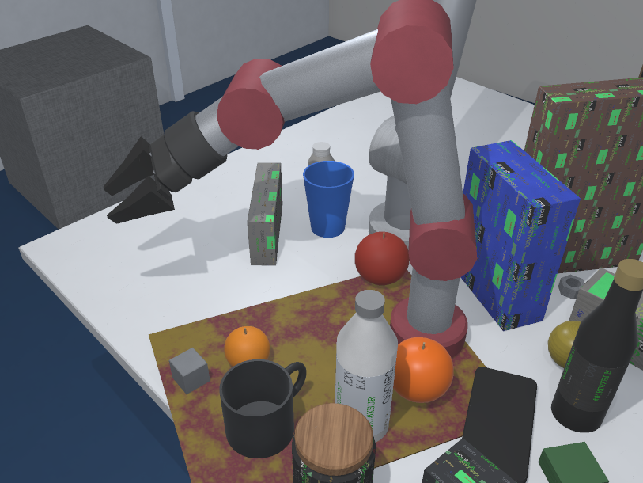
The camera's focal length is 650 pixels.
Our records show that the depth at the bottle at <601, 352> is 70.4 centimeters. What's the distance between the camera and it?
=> 70.4 centimeters
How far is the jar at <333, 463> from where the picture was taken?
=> 62.4 centimeters
